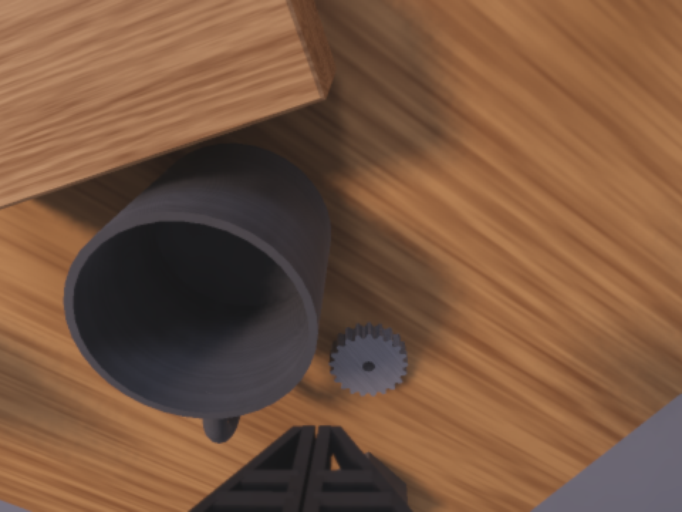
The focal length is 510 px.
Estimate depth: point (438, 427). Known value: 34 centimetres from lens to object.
34 centimetres

